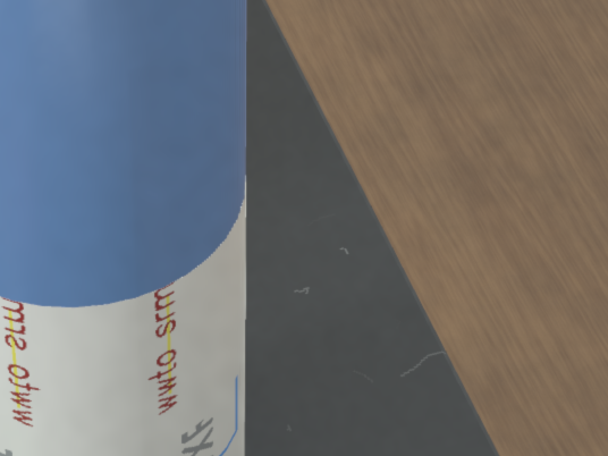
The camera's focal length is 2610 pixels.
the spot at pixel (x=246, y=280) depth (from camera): 86.2cm
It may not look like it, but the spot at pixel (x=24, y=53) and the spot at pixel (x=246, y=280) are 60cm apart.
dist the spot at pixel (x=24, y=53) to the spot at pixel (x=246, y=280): 60cm
